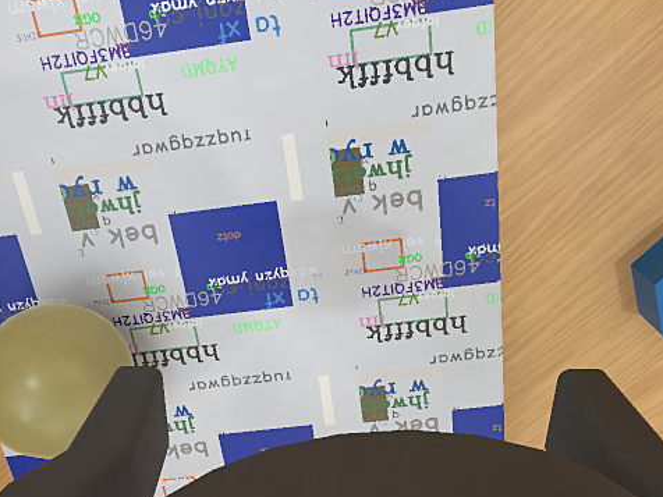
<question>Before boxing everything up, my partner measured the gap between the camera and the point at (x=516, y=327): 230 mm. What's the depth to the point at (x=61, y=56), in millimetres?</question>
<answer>roughly 171 mm</answer>
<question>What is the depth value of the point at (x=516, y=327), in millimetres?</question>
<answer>230 mm</answer>
